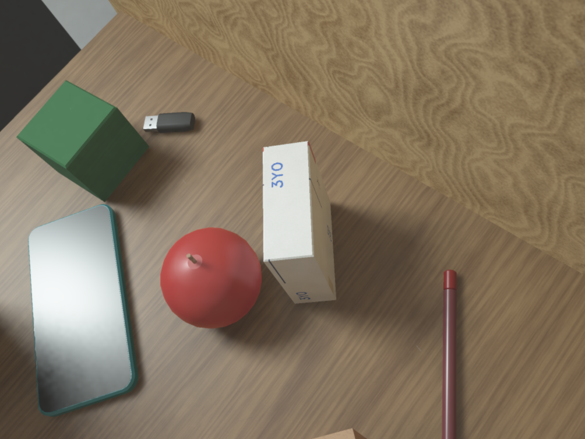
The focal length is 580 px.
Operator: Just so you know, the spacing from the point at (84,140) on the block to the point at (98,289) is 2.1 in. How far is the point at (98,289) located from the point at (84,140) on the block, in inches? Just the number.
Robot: 2.1
